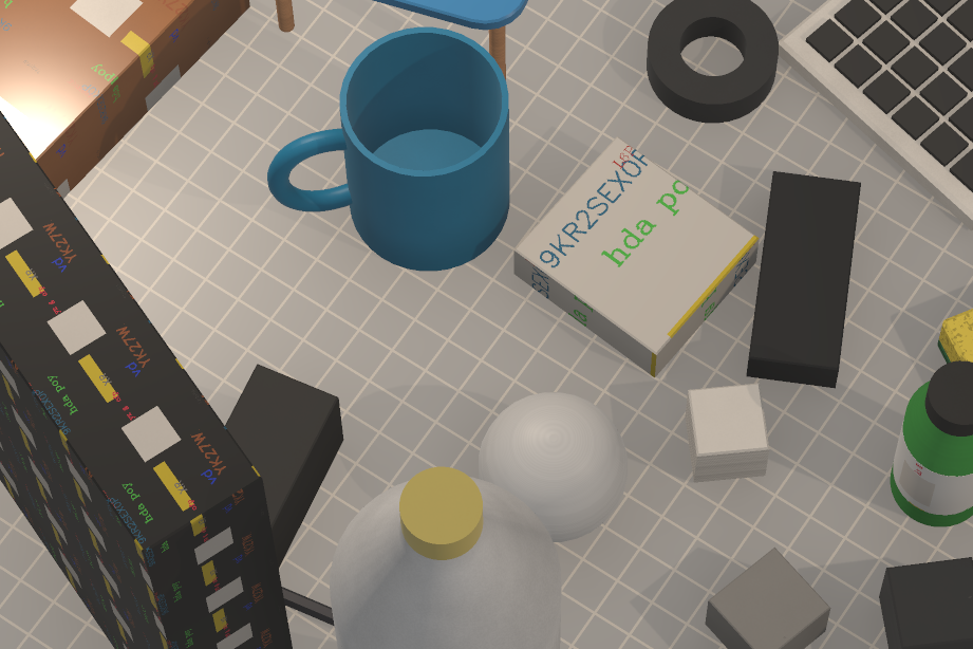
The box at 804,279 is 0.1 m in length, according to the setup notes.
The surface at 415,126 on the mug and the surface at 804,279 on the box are 0.2 m apart.
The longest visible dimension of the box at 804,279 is 0.1 m.
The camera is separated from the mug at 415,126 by 1.7 m.
